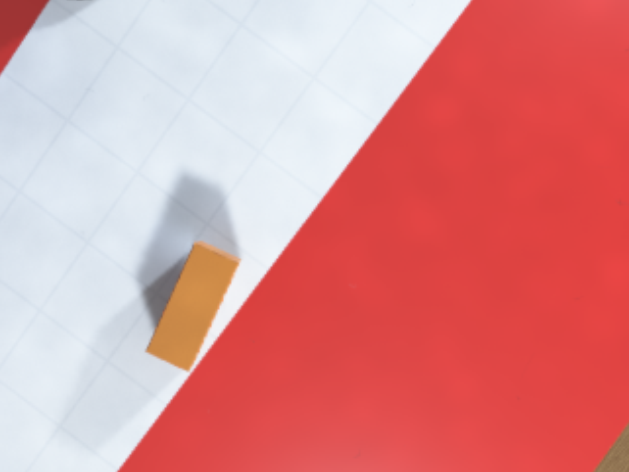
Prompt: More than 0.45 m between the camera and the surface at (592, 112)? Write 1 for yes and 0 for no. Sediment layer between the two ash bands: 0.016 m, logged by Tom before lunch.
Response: 0

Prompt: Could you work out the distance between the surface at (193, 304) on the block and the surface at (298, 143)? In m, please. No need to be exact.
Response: 0.12 m

